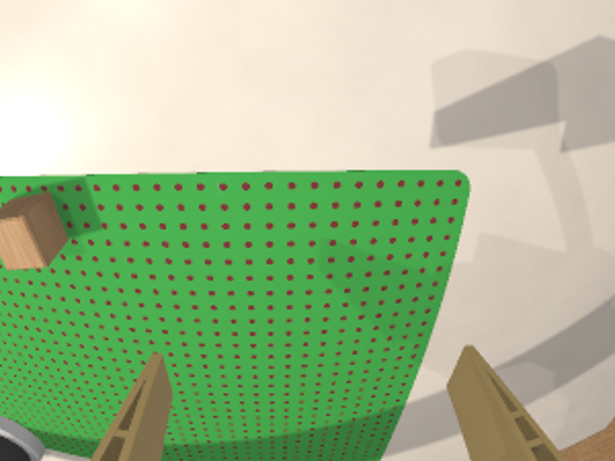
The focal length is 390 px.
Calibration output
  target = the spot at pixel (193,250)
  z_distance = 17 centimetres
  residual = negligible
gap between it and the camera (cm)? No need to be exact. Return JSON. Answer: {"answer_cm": 17}
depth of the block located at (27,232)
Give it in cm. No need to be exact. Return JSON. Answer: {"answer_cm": 13}
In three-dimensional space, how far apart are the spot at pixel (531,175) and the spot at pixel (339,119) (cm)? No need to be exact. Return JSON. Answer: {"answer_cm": 10}
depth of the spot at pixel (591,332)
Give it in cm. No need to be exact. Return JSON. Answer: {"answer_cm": 25}
